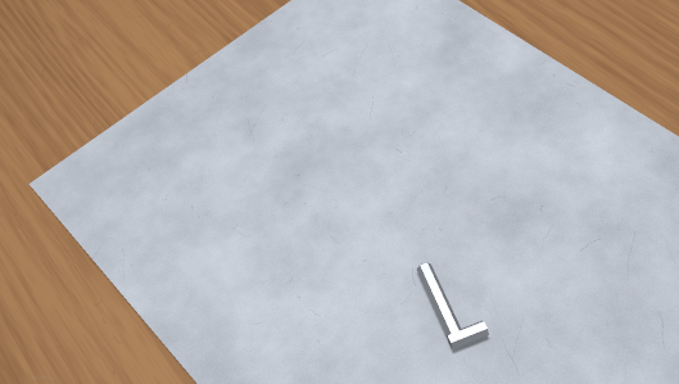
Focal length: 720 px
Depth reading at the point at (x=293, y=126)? Looks like 20.6 in.
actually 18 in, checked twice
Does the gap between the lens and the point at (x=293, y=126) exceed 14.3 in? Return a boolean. true
